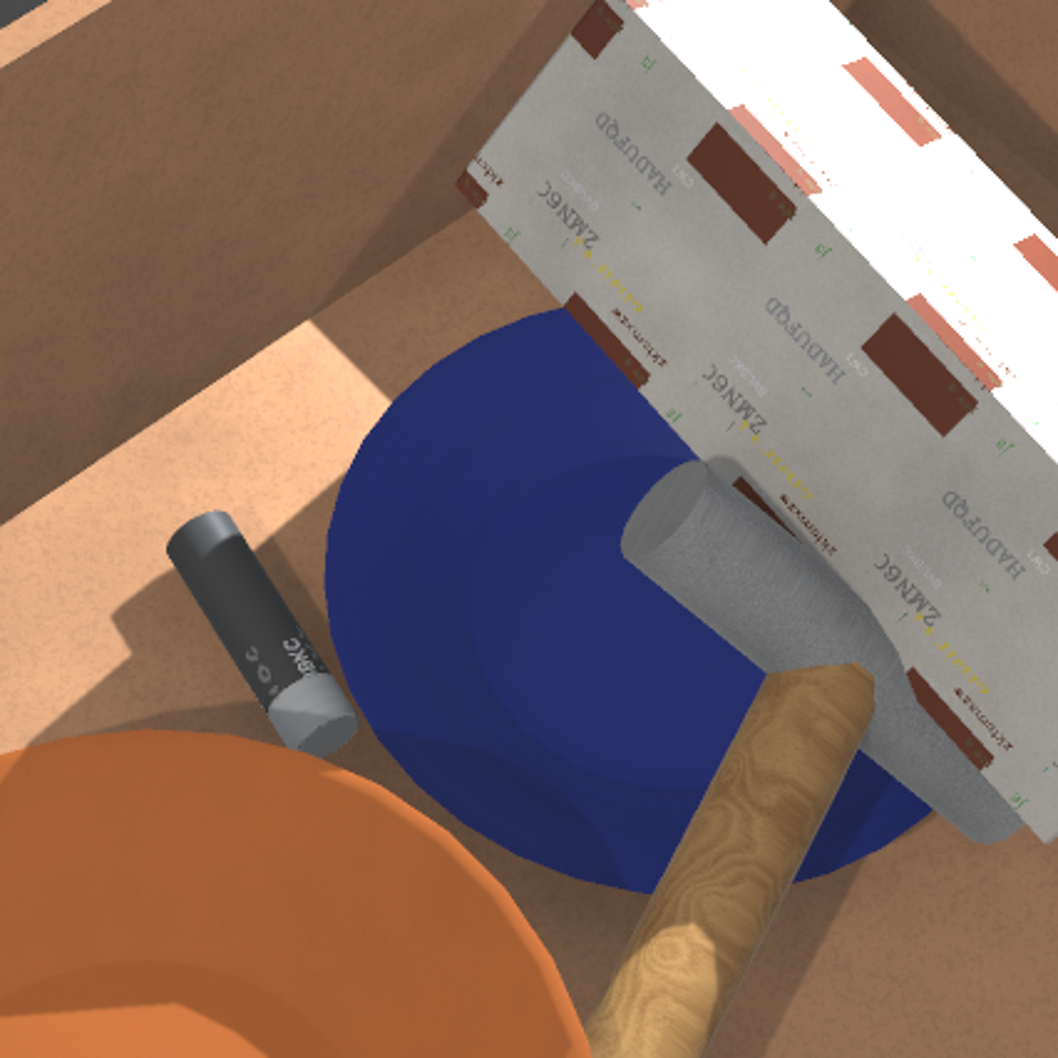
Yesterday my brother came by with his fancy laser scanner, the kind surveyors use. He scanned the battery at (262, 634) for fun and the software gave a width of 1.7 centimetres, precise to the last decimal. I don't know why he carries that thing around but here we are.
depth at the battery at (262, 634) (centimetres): 72.8
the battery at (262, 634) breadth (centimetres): 1.7
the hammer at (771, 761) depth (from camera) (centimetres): 65.6
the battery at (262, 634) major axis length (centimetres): 6.6
